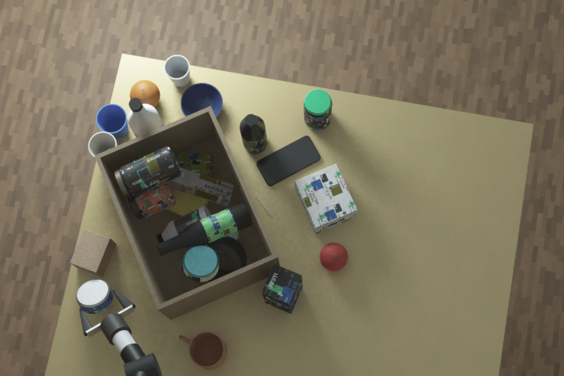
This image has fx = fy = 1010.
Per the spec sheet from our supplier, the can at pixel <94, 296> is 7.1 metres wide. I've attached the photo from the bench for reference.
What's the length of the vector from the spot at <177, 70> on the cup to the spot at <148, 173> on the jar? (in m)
0.41 metres
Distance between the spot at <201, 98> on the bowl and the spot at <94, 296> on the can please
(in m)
0.59 metres
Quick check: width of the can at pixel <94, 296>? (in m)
7.1 metres can't be right. It looks like about 0.08 metres.
